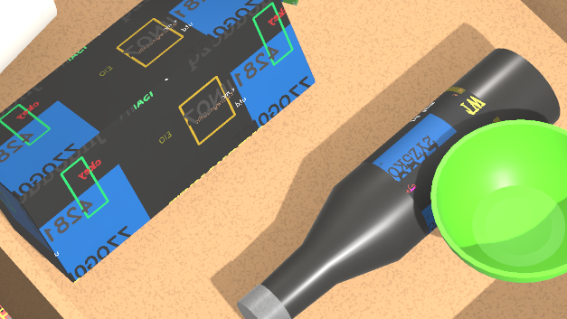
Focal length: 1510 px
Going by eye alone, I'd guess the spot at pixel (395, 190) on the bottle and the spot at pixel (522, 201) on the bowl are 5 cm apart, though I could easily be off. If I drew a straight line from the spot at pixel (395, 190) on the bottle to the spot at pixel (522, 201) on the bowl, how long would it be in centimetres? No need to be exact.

~8 cm

